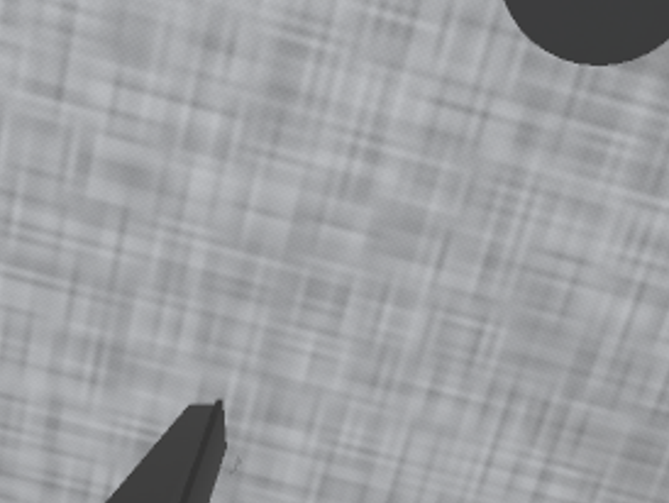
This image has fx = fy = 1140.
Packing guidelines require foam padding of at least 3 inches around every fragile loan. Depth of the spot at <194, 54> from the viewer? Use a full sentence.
The camera sees the spot at <194, 54> at a depth of 7.8 inches.
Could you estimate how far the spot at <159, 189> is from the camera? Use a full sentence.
Relative to the camera, the spot at <159, 189> sits at a depth of 8.2 inches.
